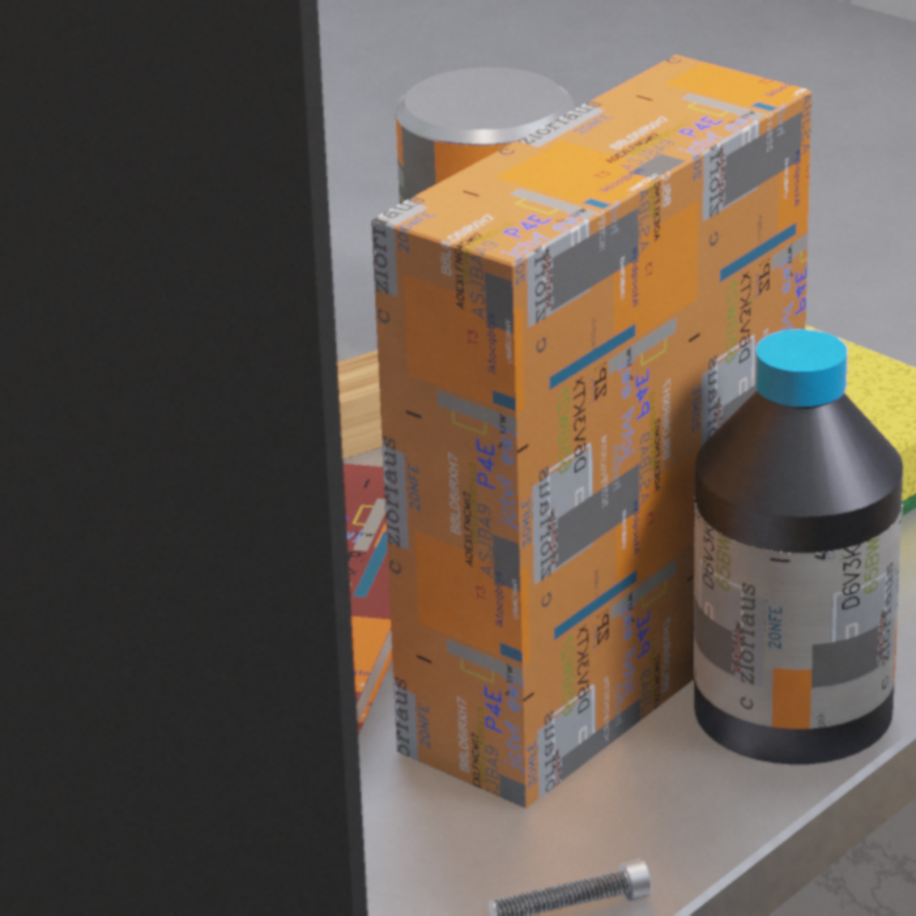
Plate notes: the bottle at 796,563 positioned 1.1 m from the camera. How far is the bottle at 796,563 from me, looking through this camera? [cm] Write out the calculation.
Depth = 110.0 cm, as given
So the depth is 110.0 cm.
